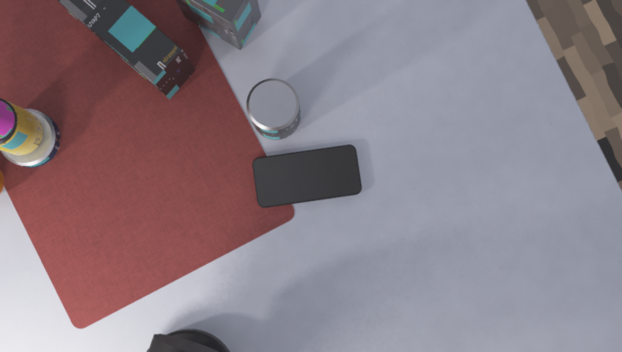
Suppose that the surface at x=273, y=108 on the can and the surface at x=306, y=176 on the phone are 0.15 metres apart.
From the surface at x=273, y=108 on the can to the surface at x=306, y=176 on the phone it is 0.15 metres.
